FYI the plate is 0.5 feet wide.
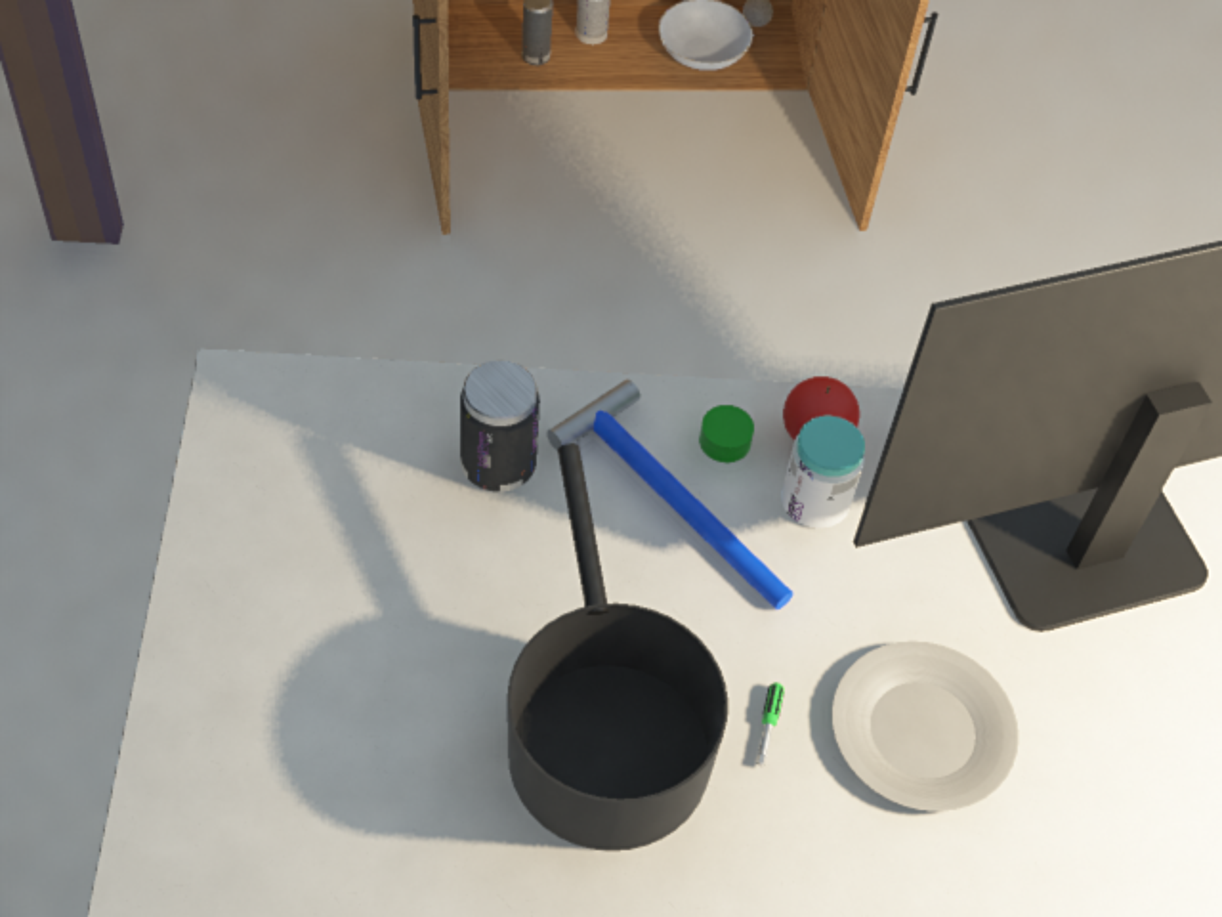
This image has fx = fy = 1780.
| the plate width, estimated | 0.5 feet |
